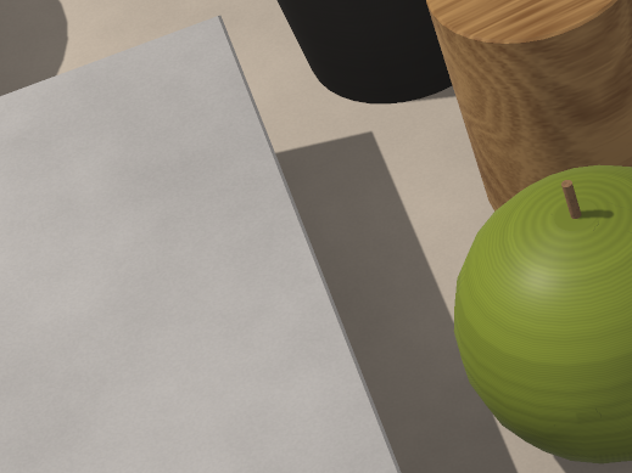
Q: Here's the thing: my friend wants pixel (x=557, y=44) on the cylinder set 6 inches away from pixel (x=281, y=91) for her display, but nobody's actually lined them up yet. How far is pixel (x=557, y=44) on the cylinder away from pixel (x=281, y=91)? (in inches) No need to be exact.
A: About 5 inches.
